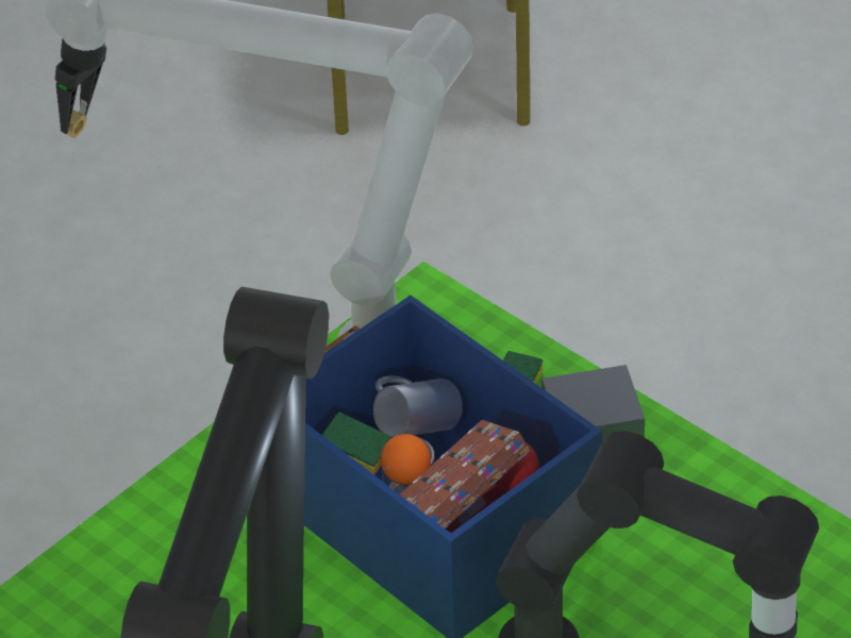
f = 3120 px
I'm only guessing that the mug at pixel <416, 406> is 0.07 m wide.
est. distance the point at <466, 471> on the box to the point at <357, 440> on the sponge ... 0.21 m
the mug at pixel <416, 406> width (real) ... 0.08 m
